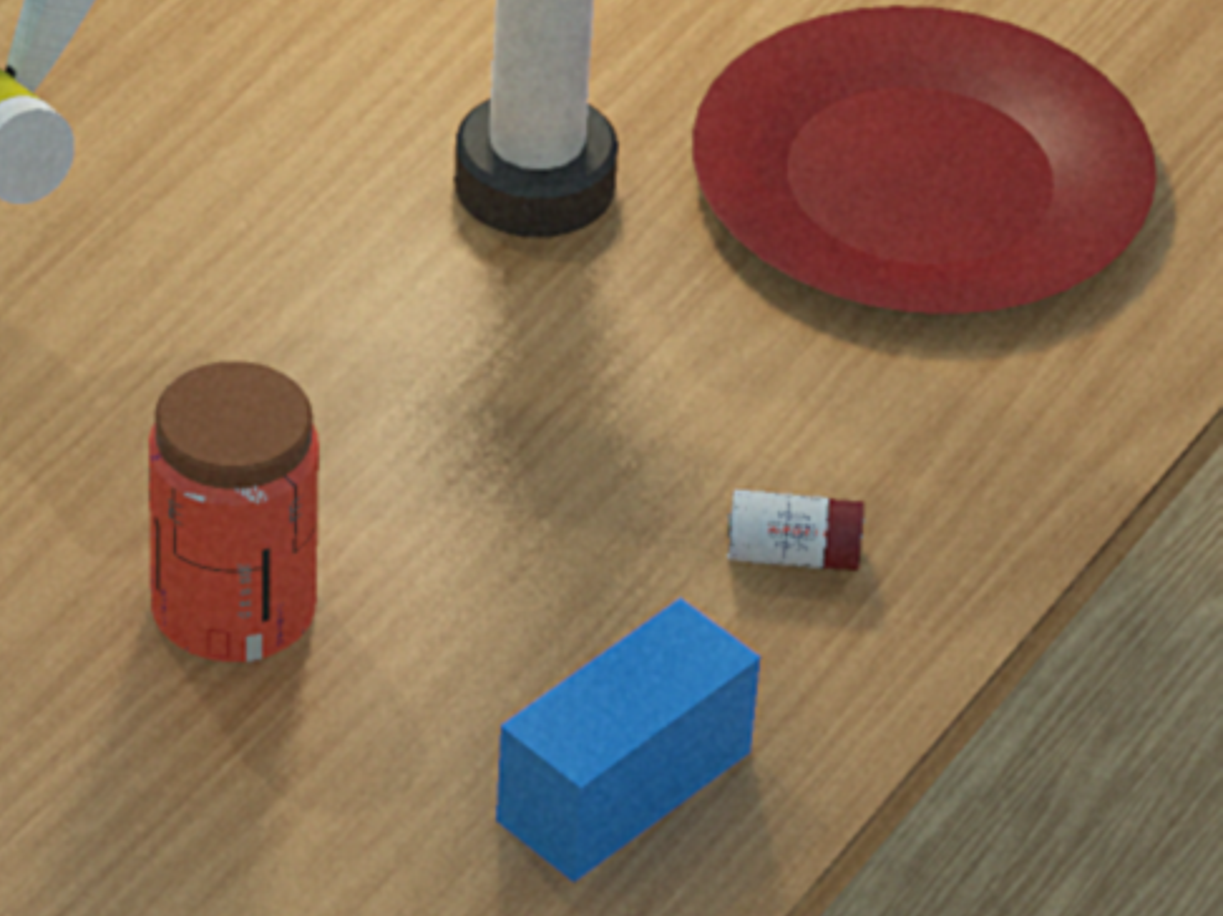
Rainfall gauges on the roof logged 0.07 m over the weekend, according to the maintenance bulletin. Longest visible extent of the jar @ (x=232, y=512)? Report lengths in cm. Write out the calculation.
Depth ≈ 233.3 cm
Edges: (234, 361), (234, 660)
Size in the image = 660 - 361 = 299 px
Focal length ≈ 5110 px
True size = depth * size in the image / focal length = 233.3 * 299 / 5110 = 13.7 cm
